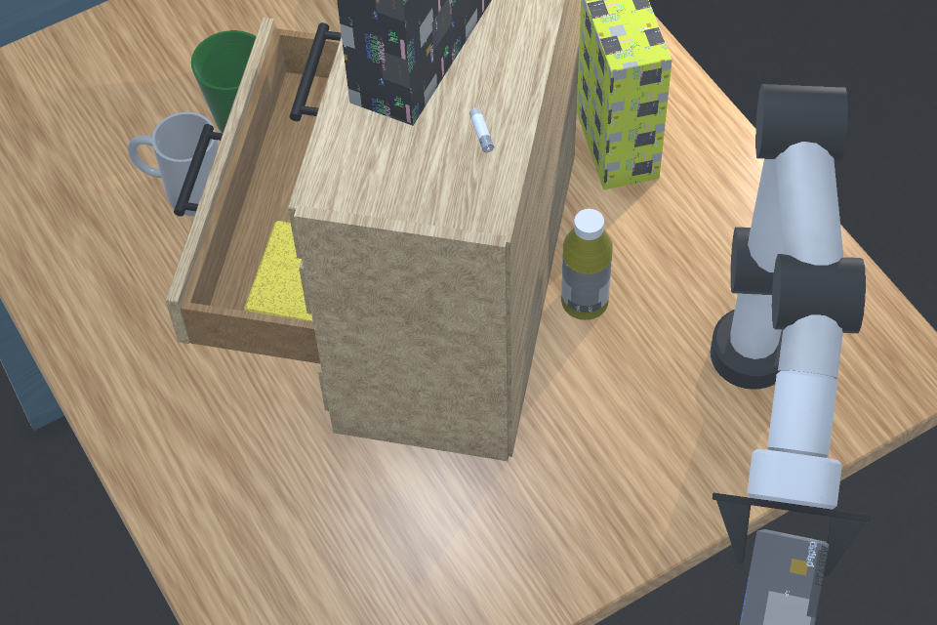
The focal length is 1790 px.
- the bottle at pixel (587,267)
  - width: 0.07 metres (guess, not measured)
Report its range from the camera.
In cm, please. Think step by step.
Real span ≈ 4.9 cm
Endpoints: (562, 263), (610, 266)
Span in pixels = √((610 - 562)² + (266 - 263)²) = 48 px
Distance from the camera = focal length × real span / span in pixels = 1790 × 4.9 / 48 = 182.7 cm
